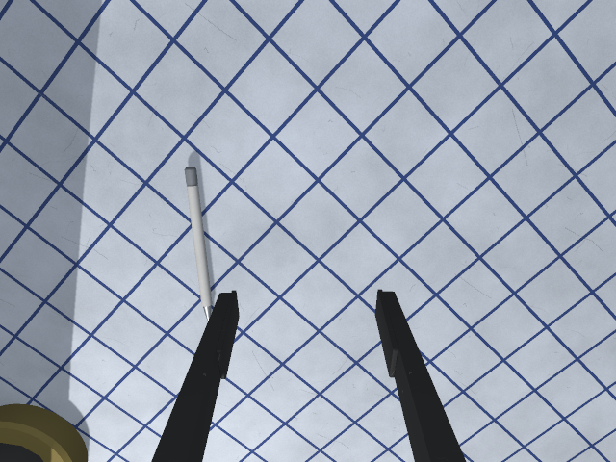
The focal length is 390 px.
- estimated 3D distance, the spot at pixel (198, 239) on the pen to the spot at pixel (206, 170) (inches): 1.7
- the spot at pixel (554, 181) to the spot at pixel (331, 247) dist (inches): 5.8
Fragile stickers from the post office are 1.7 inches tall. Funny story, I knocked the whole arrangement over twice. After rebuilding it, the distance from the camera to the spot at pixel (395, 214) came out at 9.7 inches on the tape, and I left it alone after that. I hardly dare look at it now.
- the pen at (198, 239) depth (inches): 9.6
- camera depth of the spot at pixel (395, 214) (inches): 9.7
